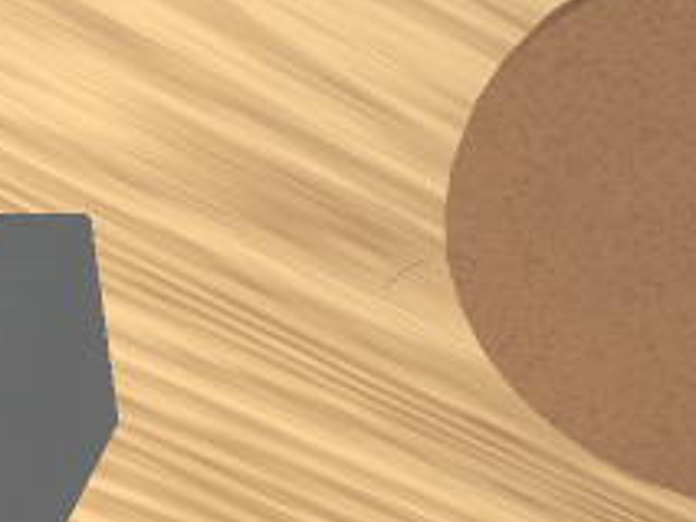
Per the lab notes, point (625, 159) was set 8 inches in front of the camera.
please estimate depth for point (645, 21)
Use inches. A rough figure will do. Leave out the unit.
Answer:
7
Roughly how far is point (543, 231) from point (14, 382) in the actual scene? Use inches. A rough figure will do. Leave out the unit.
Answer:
4
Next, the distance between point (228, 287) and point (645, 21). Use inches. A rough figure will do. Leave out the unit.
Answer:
3
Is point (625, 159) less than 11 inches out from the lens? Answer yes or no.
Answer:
yes
